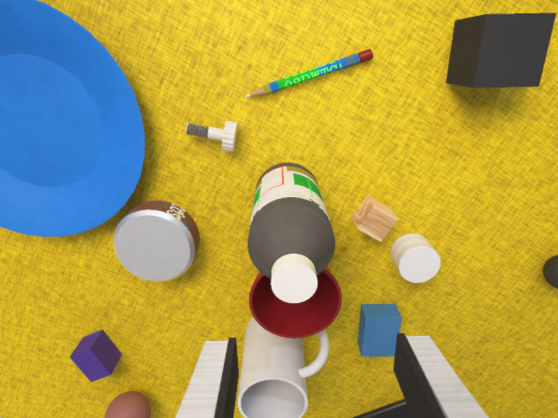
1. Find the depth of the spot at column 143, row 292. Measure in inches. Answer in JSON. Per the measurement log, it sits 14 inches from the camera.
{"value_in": 14}
